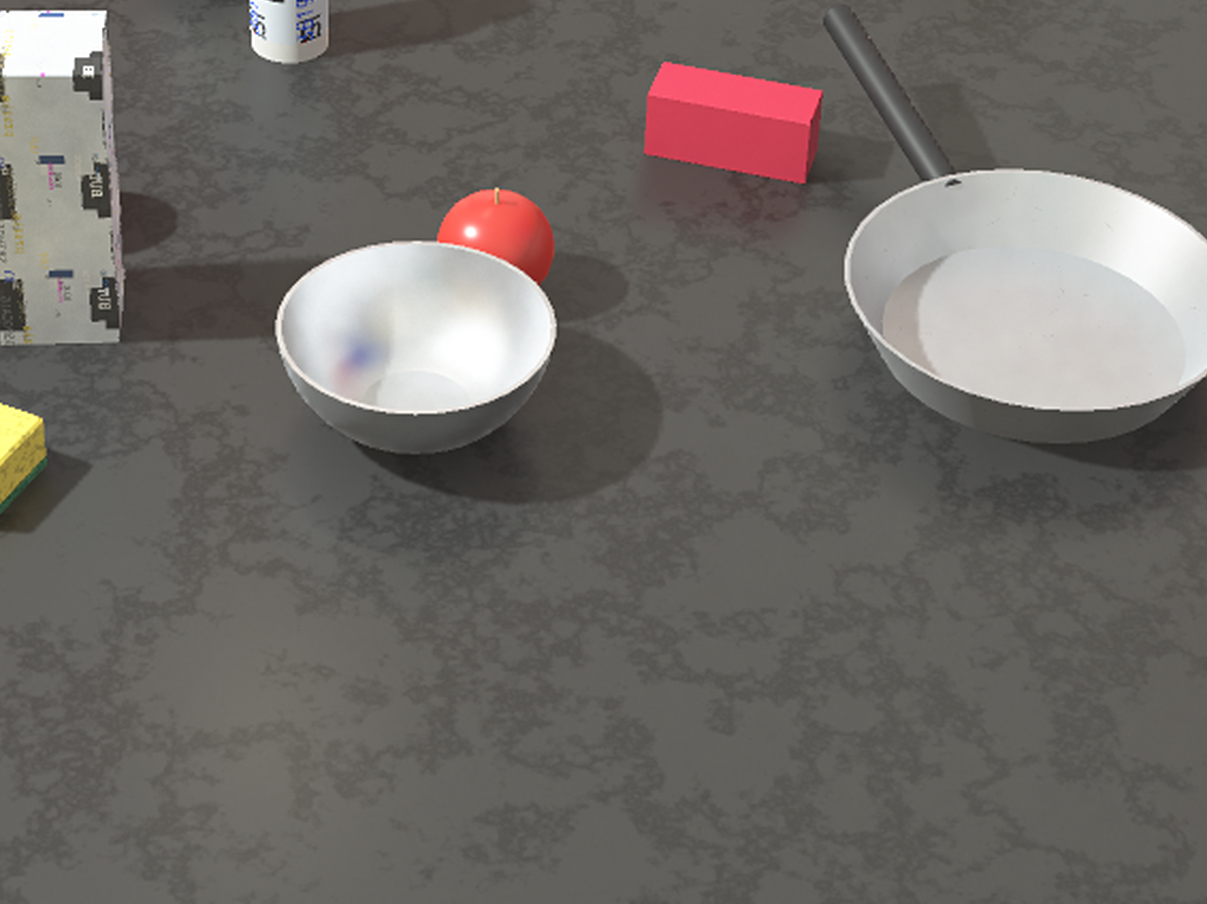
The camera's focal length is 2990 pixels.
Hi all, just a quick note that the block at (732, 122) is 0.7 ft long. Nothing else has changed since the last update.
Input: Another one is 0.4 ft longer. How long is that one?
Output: 1.1 ft.
